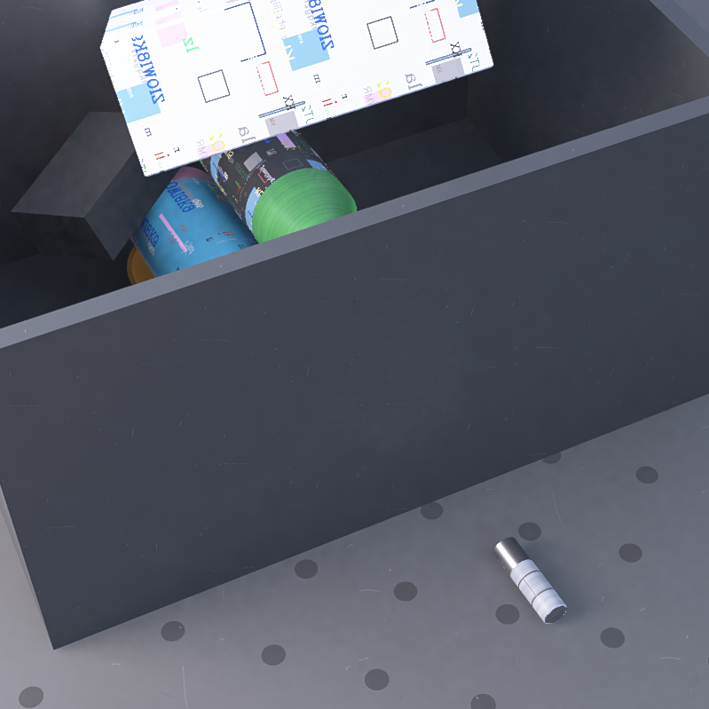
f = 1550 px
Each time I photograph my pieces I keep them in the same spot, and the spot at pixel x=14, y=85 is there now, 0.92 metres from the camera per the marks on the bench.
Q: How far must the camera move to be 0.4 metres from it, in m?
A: 0.52 metres.
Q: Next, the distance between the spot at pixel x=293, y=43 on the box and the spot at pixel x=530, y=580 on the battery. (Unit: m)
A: Approx. 0.305 metres.
